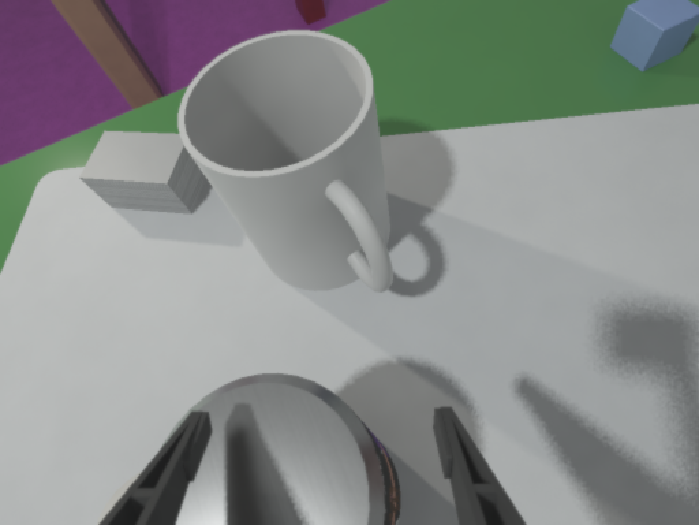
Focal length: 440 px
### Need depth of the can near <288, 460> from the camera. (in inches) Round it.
5 inches

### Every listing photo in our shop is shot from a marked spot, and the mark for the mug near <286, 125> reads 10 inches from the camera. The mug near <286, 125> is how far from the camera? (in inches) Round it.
10 inches

